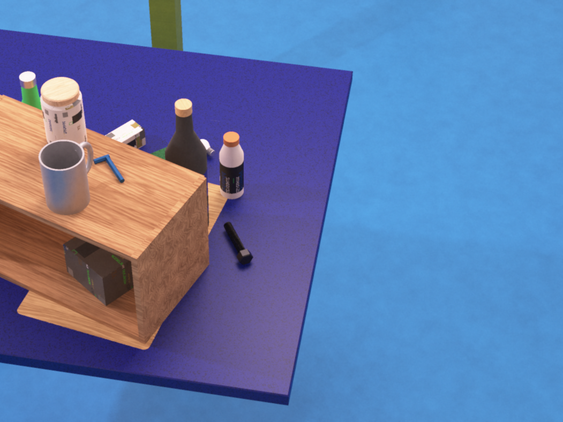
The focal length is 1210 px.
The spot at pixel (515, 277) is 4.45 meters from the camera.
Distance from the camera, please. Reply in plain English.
Along the camera's viewing axis, the spot at pixel (515, 277) is 4.45 meters out.
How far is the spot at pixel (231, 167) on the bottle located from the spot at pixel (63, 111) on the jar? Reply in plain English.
The spot at pixel (231, 167) on the bottle and the spot at pixel (63, 111) on the jar are 0.5 meters apart.
